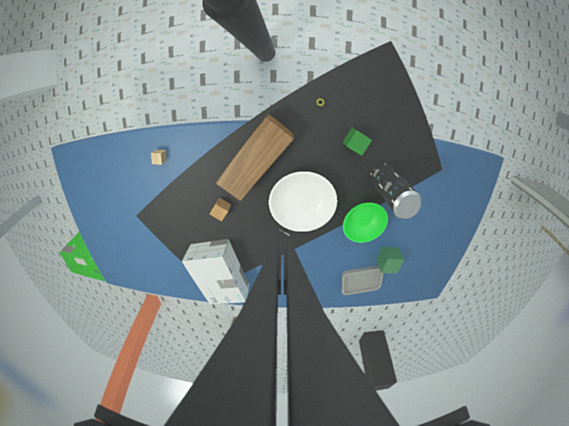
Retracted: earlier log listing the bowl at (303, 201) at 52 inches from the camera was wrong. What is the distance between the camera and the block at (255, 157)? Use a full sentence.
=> The range from the camera to the block at (255, 157) is 15.1 inches.
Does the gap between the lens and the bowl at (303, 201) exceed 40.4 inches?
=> No.
